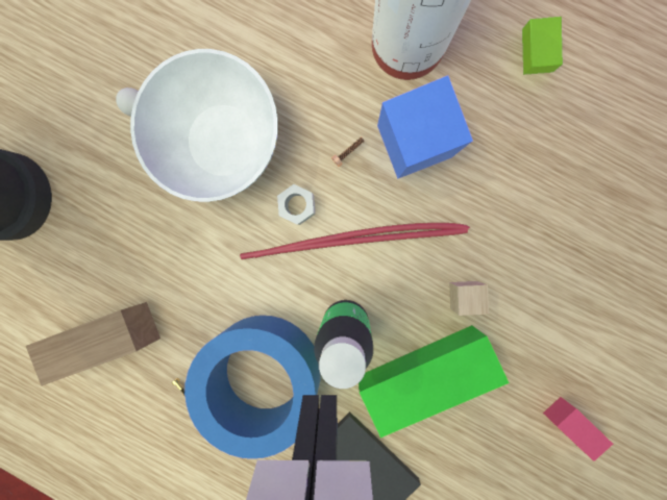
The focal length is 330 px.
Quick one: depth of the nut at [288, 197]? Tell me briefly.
Roughly 0.305 meters.

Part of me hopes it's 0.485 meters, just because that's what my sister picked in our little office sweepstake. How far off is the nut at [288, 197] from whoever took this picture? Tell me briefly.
Roughly 0.305 meters.

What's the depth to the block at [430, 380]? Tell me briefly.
Roughly 0.282 meters.

